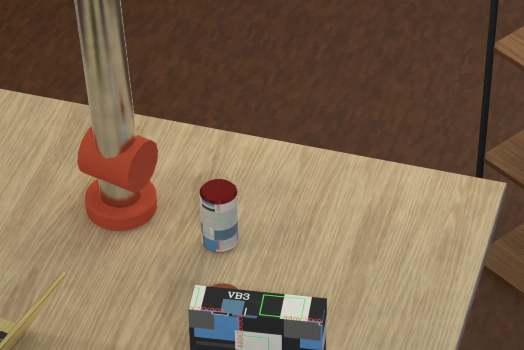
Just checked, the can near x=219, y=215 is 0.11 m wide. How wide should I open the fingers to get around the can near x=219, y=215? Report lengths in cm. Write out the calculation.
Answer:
Actual size ≈ 11.0 cm (your figure)
There's nothing to calculate: the width is 11.0 cm.
